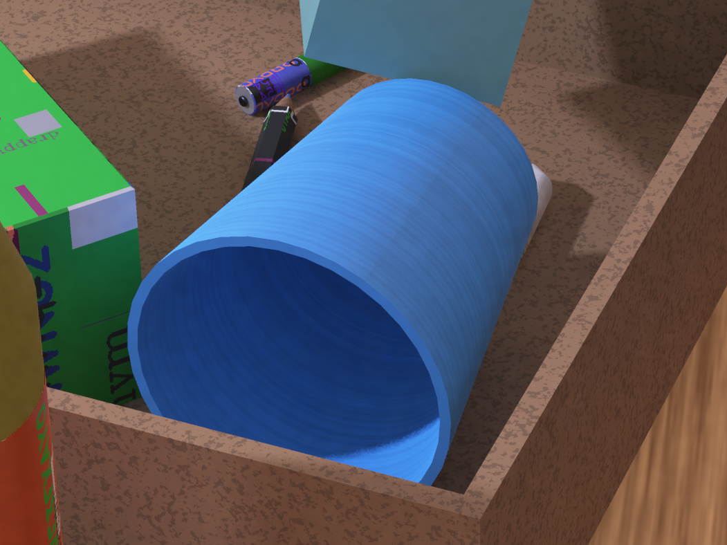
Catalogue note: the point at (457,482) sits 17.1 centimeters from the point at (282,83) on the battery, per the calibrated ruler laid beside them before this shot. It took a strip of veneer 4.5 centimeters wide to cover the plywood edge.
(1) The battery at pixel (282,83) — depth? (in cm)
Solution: approximately 85 centimeters
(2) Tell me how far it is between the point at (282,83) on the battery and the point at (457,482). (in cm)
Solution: 17.1 centimeters
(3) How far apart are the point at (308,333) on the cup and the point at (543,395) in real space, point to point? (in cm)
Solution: approximately 11.2 centimeters
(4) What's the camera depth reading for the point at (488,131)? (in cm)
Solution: approximately 72.8 centimeters
